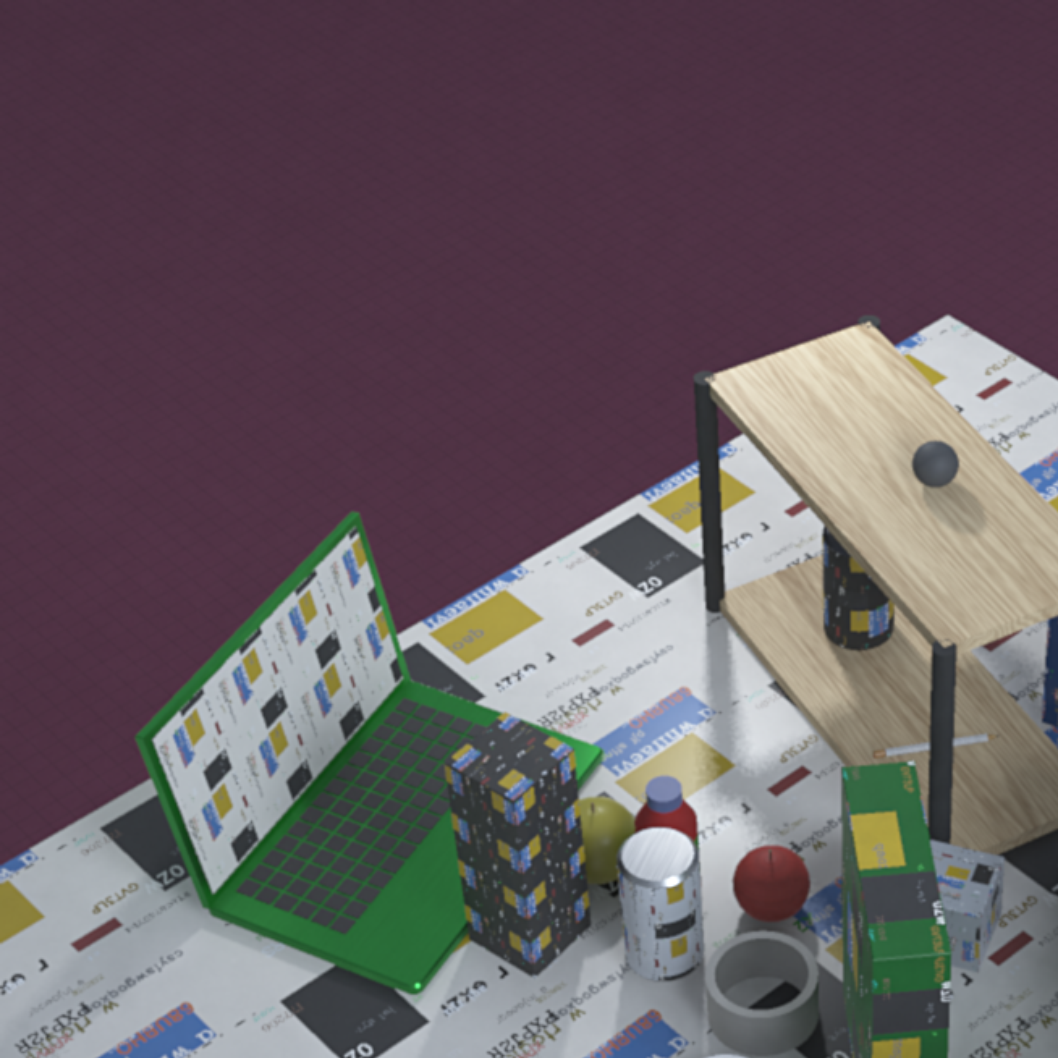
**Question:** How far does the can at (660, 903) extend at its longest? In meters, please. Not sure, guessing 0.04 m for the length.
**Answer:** 0.13

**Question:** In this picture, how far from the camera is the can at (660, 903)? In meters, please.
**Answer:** 2.21

